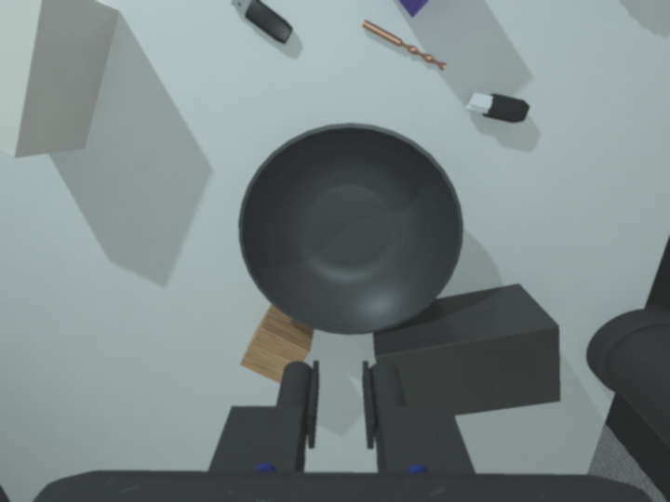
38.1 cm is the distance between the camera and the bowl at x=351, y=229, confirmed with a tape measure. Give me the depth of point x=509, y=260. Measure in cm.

39 cm.

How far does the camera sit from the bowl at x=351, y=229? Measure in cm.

38.1 cm.

